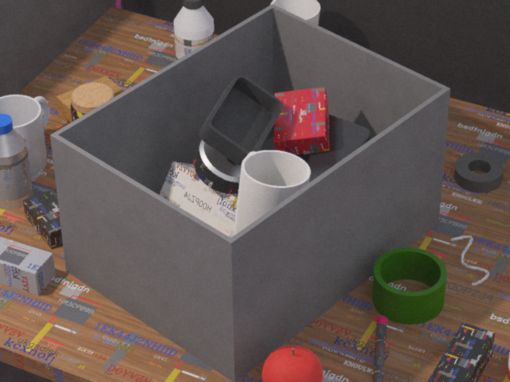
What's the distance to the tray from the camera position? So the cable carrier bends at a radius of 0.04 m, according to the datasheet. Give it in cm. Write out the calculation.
Actual size ≈ 7.5 cm
Opposite edges: (215, 104), (266, 136)
Size in pixels = sqrt((266 - 215)^2 + (136 - 104)^2) = 60 px
Focal length ≈ 1530 px
Depth = focal length * actual size / size in pixels = 1530 * 7.5 / 60 = 191.2 cm
